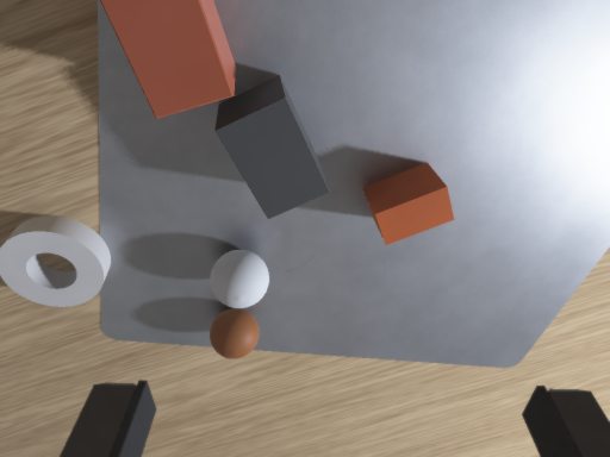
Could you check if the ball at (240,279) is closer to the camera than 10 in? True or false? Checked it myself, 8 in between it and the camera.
true
